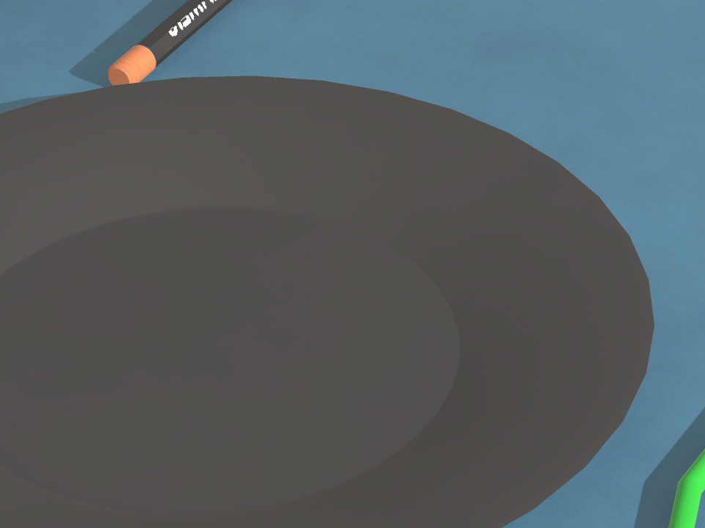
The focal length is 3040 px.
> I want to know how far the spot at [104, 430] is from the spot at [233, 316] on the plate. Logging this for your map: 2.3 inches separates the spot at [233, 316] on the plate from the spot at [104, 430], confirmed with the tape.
2.3 inches.
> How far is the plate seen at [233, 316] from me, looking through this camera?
32.5 inches.
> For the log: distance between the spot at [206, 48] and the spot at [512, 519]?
10.6 inches.
